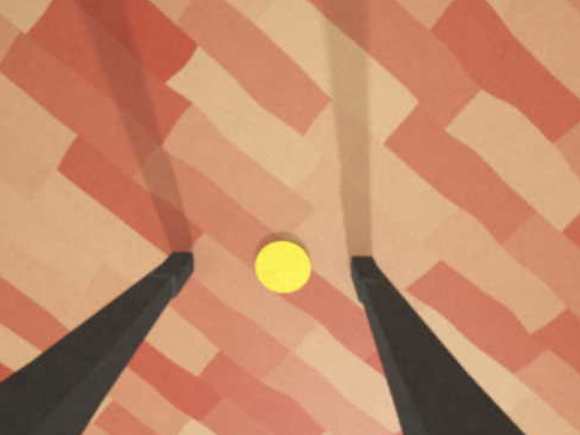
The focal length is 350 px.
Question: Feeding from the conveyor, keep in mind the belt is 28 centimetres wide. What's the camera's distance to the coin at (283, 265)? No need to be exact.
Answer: 14 centimetres.

